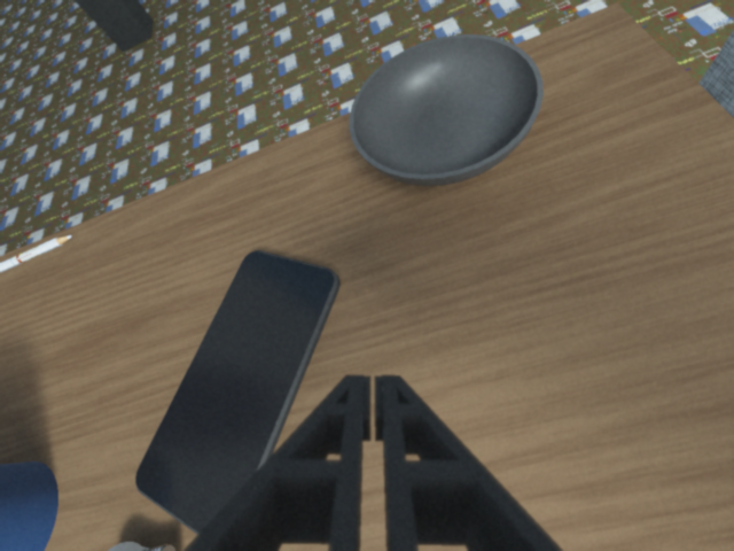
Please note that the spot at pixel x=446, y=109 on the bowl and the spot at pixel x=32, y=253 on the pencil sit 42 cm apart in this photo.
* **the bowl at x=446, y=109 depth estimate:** 27 cm.
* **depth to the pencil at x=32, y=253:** 35 cm.
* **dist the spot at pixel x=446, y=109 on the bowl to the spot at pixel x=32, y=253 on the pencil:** 42 cm.
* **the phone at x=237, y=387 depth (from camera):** 22 cm.
